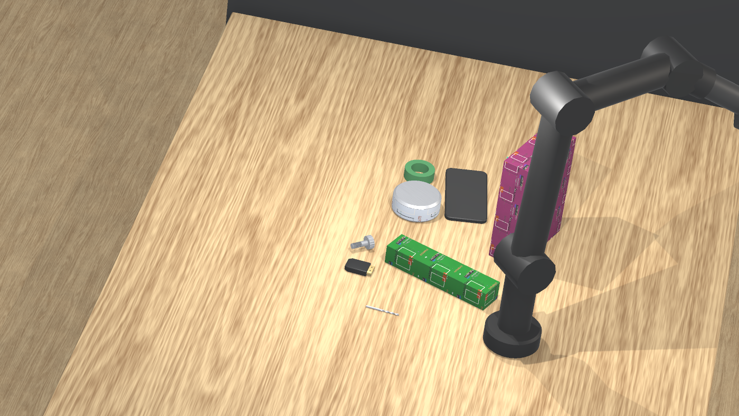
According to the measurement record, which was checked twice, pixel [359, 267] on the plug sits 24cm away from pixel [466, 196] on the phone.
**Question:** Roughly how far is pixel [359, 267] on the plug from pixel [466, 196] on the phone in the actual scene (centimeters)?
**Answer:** 24cm.

